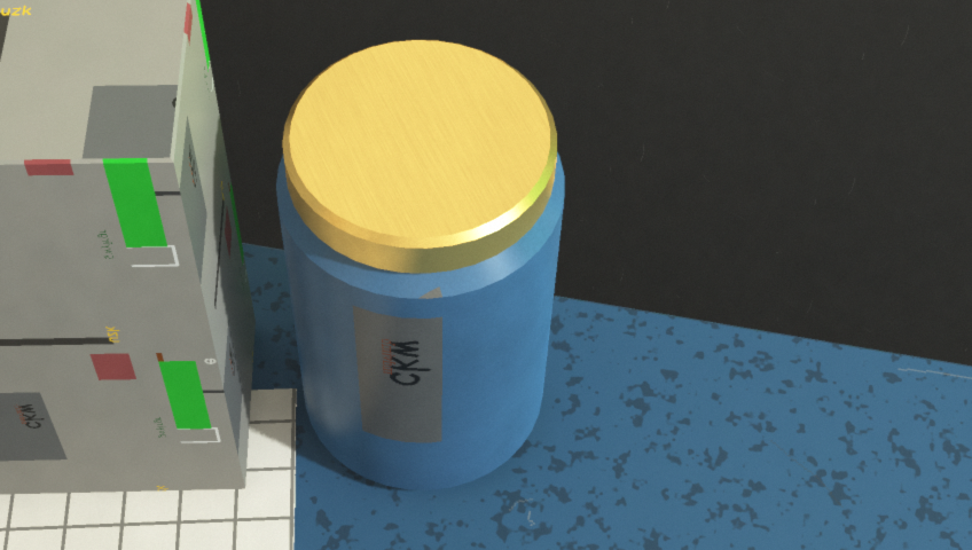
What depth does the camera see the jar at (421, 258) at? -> 39.1 cm
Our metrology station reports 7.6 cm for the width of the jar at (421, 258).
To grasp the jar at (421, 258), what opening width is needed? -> 7.6 cm
